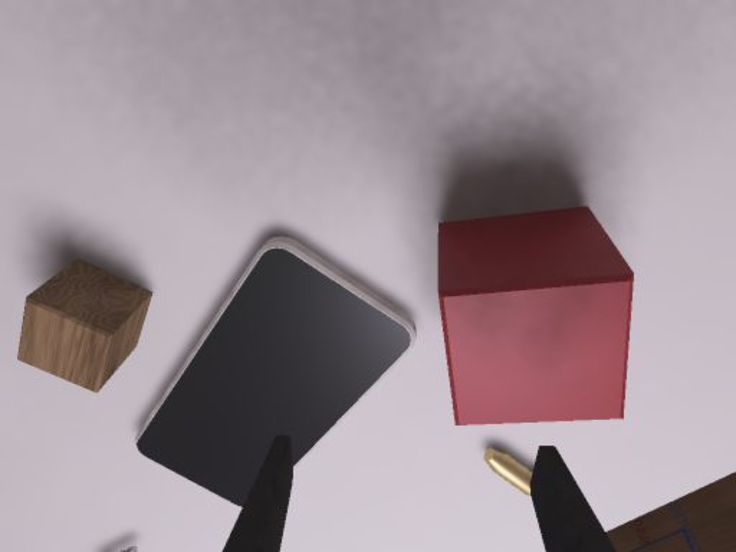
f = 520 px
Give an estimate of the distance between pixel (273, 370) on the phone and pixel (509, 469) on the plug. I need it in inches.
4.6
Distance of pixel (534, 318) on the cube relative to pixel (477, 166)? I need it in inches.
2.4
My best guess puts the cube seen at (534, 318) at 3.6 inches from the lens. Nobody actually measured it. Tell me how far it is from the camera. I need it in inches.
5.8
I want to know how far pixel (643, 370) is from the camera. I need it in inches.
8.5
